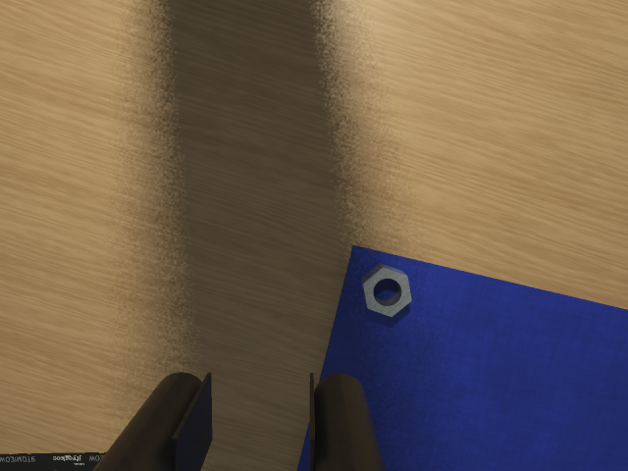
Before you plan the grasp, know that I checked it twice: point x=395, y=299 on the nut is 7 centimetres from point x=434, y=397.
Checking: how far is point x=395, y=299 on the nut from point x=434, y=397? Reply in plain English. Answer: It comes to 7 centimetres.
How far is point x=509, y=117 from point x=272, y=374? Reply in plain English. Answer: I get 21 centimetres.
